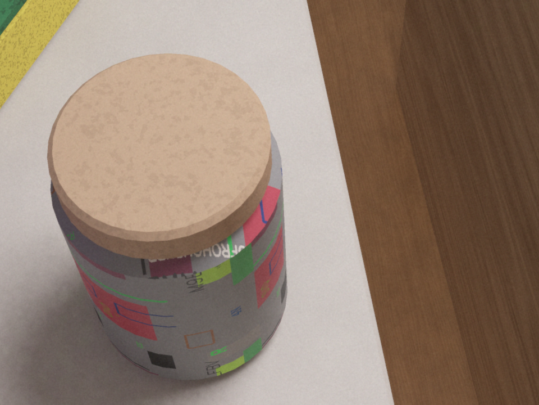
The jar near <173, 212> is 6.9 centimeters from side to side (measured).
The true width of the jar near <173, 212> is 6.9 centimeters.
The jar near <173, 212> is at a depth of 29.3 centimeters.
